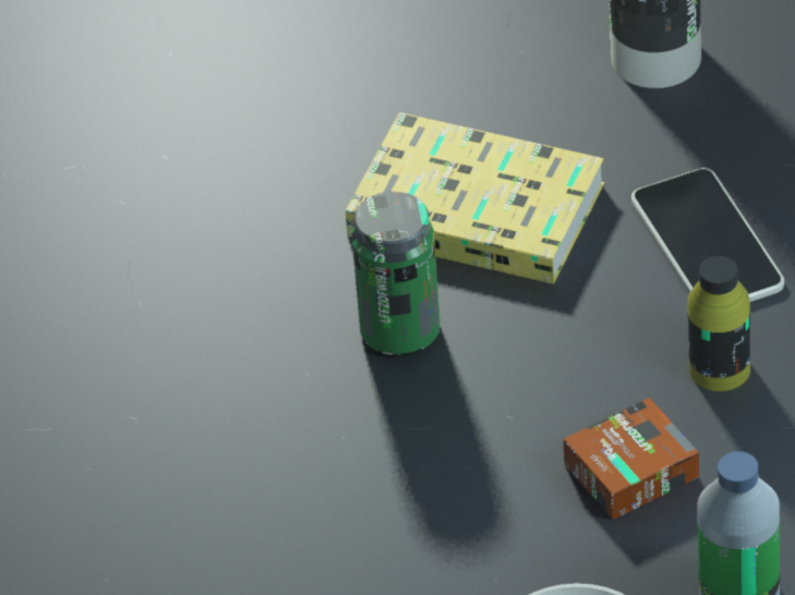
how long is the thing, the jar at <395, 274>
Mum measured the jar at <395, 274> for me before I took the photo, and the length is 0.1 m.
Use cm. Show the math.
True size = 10.0 cm (as stated)
No estimate is needed, so the answer is 10.0 cm.
